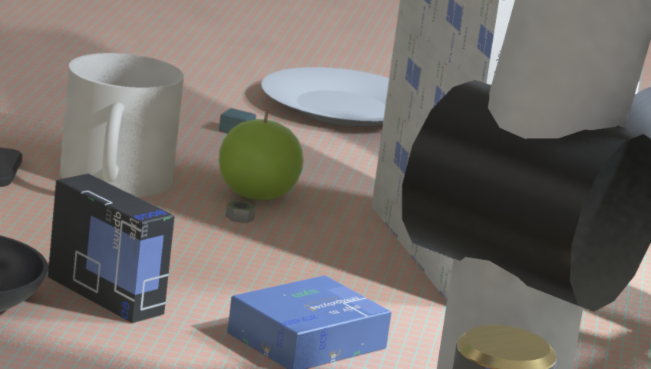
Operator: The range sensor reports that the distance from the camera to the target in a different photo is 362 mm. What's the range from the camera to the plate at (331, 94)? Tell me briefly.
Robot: The z-distance from the camera to the plate at (331, 94) is 1965 mm.
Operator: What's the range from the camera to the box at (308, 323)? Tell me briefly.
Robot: The camera sees the box at (308, 323) at a depth of 1414 mm.
